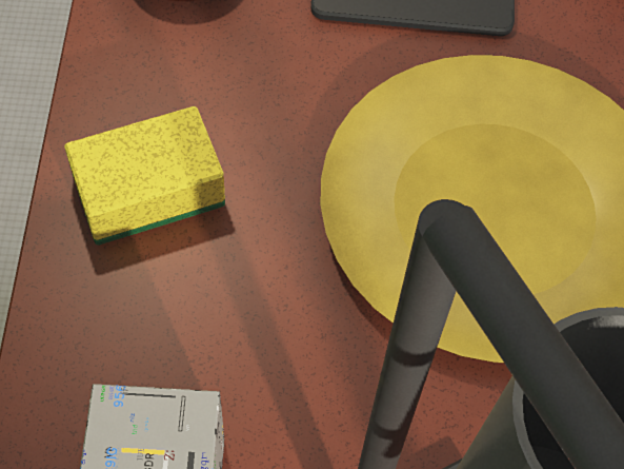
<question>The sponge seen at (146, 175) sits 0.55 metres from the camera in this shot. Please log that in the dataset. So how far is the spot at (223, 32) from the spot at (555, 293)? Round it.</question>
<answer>Straight line: 0.24 metres.</answer>
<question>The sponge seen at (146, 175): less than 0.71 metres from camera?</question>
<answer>yes</answer>
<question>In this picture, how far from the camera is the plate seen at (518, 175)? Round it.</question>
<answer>Depth: 0.59 metres.</answer>
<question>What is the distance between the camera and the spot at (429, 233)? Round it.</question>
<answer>That's 0.23 metres.</answer>
